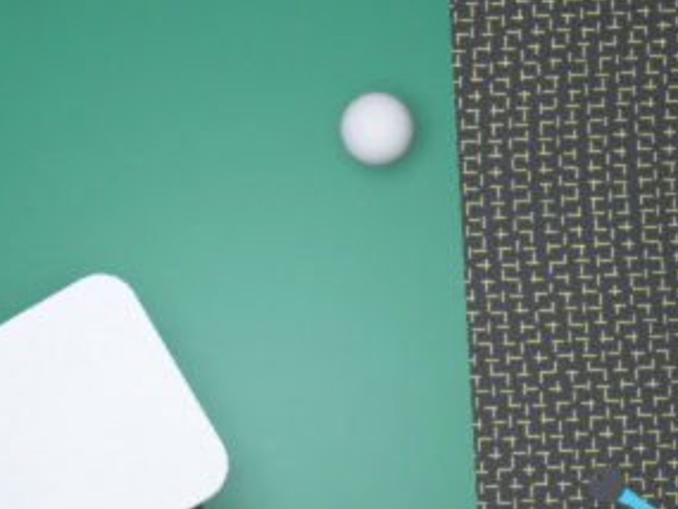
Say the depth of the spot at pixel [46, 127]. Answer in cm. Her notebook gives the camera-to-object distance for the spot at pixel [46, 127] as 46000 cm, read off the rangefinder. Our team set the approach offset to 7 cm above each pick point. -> Roughly 222 cm. The 46000 cm figure must have the wrong number or unit.
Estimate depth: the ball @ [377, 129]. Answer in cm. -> 218 cm
